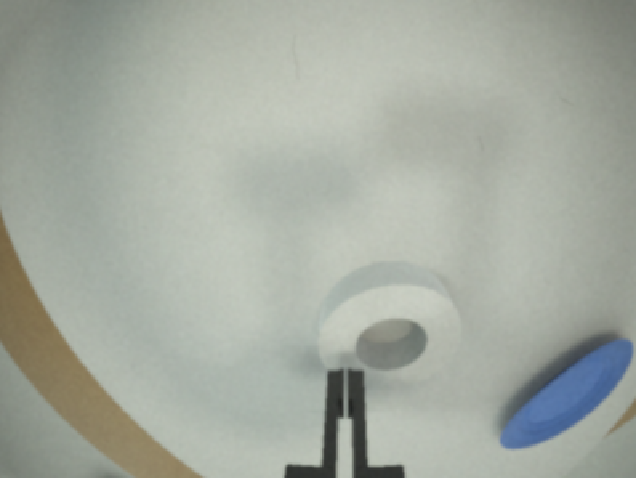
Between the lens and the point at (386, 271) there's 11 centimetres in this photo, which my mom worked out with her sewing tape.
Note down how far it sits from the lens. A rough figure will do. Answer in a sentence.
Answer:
The camera sees the point at (386, 271) at a depth of 11 centimetres.
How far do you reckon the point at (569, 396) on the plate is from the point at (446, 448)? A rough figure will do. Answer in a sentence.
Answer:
The Euclidean distance from the point at (569, 396) on the plate to the point at (446, 448) measures 13 centimetres.
